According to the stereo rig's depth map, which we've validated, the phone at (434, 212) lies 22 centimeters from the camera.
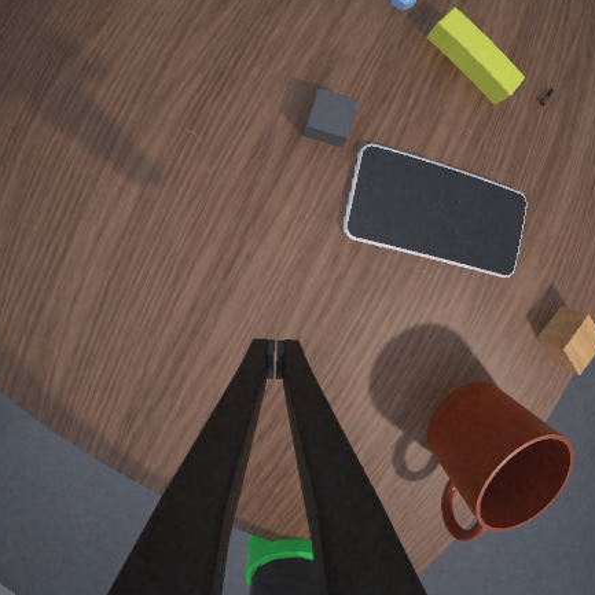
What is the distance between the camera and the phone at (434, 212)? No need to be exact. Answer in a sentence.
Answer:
The phone at (434, 212) is at a depth of 22 centimeters.
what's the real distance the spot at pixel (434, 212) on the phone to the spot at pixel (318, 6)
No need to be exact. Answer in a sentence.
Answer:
Measured in 3D, the distance from the spot at pixel (434, 212) on the phone to the spot at pixel (318, 6) is 16 centimeters.
